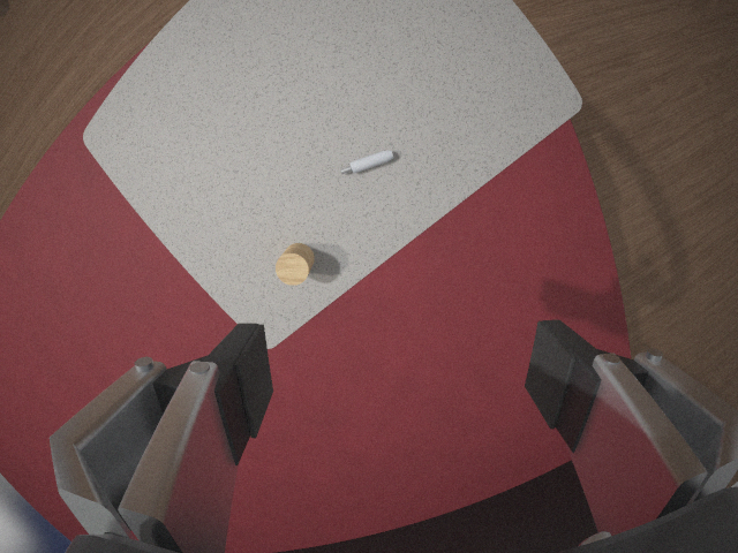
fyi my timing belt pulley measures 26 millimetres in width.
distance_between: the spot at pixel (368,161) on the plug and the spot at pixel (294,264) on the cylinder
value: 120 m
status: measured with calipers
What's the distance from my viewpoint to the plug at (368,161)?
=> 328 millimetres
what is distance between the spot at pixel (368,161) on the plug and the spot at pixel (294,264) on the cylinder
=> 120 m can't be right. It looks like about 117 millimetres.
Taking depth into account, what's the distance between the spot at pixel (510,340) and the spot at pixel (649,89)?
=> 1395 millimetres
